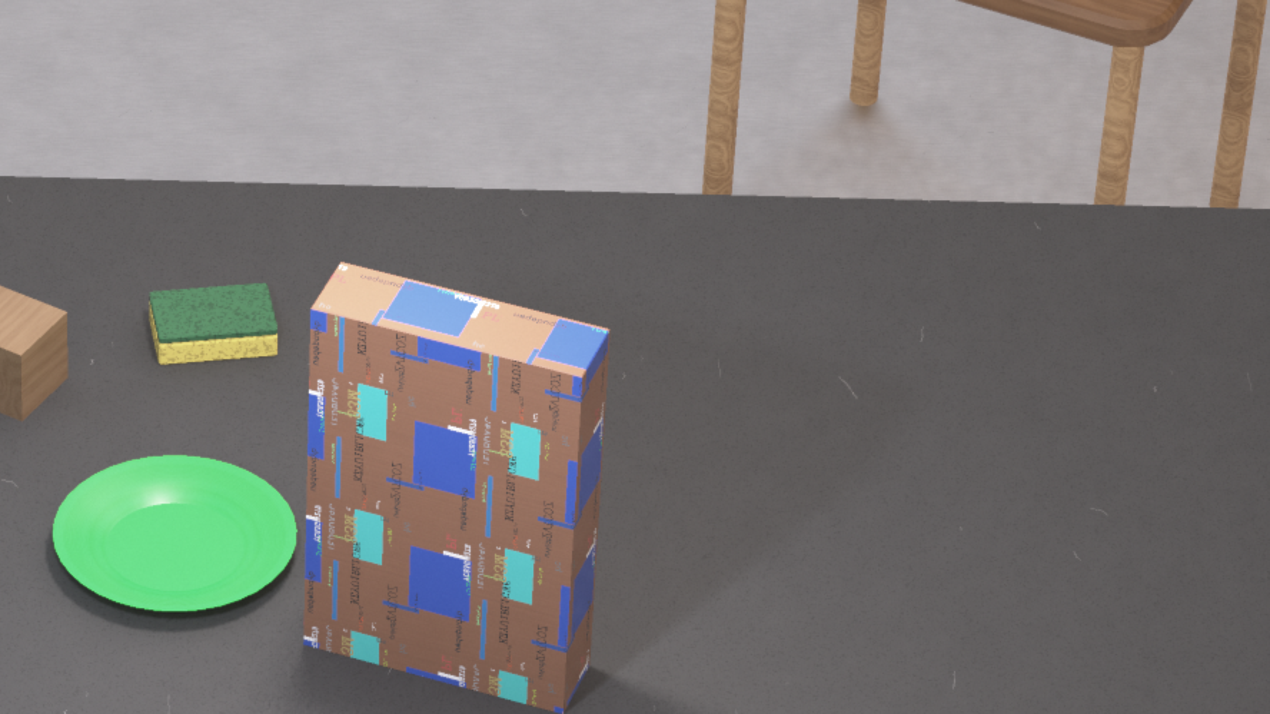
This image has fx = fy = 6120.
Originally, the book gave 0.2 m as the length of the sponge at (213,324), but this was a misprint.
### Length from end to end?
0.09 m

